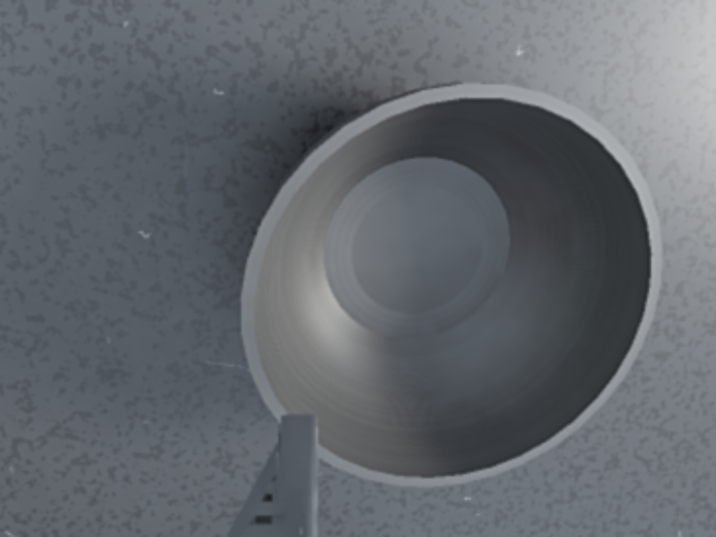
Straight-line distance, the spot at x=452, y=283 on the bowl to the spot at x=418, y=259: 14 mm.
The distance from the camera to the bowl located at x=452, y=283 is 213 mm.
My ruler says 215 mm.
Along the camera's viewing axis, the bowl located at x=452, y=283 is 215 mm out.
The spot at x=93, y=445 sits 217 mm from the camera.
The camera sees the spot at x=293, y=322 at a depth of 194 mm.
